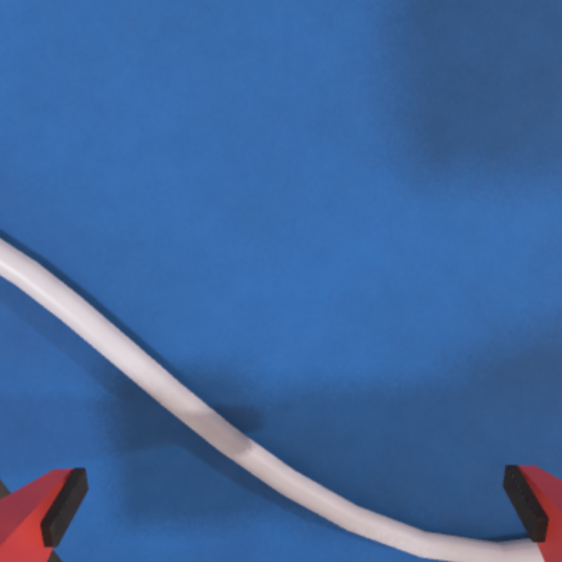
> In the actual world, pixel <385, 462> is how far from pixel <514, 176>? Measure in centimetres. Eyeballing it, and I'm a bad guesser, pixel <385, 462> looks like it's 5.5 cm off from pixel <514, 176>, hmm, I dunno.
7.4 cm
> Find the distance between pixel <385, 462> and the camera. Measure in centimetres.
12.7 cm
